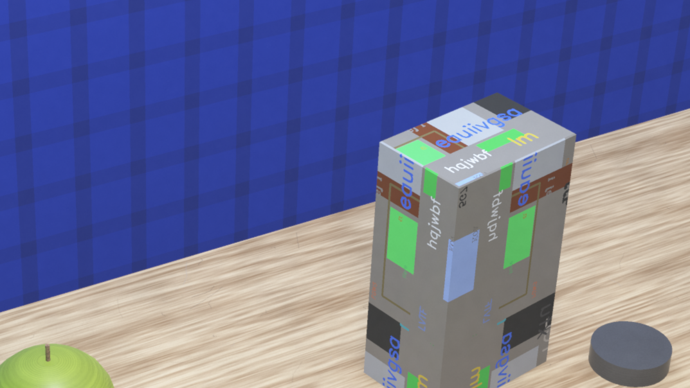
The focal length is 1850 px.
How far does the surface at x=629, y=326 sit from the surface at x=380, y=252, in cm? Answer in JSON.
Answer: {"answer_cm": 18.5}
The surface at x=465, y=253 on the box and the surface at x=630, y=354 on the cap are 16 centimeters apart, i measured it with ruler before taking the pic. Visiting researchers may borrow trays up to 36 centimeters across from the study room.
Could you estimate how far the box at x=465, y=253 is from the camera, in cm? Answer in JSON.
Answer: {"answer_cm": 103.1}
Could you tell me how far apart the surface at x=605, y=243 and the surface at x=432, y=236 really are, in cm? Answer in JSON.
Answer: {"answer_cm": 26.5}
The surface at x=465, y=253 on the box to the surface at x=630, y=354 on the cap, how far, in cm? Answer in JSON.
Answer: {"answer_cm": 16}
